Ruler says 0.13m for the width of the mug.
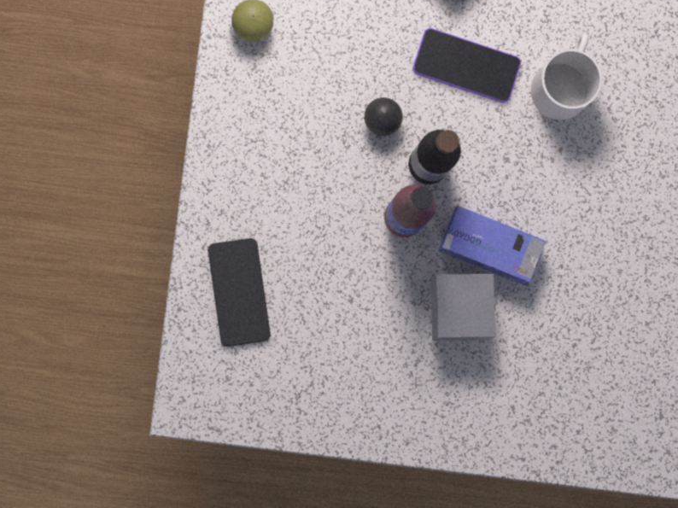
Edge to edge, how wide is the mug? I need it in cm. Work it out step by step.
True size ≈ 13.0 cm (as stated)
So the width is 13.0 cm.
